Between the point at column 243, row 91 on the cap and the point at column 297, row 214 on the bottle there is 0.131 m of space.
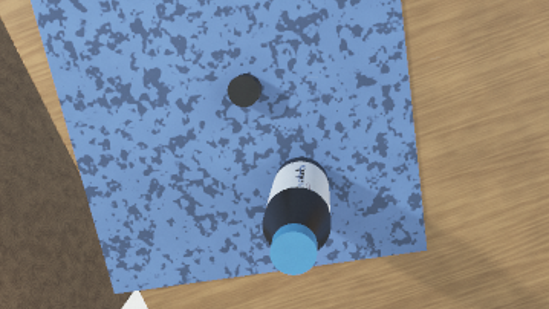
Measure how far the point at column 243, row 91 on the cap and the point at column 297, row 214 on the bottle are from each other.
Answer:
You said it's 0.131 m.
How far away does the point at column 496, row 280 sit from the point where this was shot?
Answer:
0.444 m.
